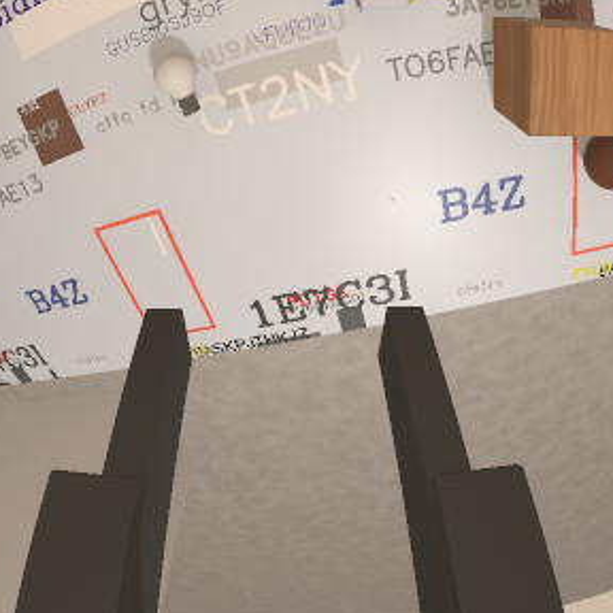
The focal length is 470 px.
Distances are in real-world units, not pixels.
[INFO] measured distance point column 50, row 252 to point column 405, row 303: 0.284 metres
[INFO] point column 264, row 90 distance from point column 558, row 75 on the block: 0.168 metres
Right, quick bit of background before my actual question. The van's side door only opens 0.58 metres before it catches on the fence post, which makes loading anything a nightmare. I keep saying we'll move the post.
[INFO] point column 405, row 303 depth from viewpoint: 0.358 metres
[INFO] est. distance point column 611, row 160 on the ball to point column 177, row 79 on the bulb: 0.265 metres
